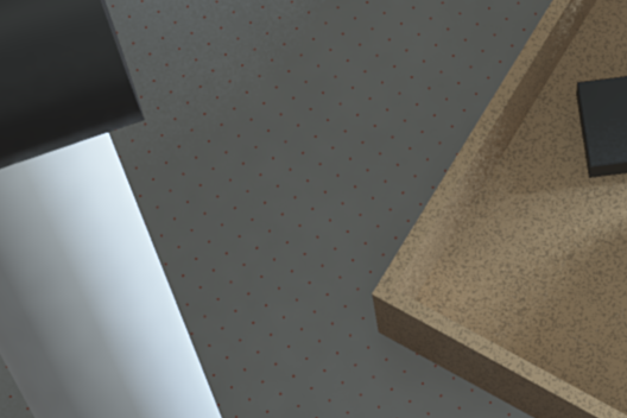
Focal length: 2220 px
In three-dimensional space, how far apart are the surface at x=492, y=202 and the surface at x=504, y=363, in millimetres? 145 millimeters
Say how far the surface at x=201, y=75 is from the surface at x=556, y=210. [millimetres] 243 millimeters
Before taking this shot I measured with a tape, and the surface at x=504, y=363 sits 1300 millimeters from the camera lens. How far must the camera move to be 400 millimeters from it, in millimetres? 900 millimeters
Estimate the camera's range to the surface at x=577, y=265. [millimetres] 1396 millimeters
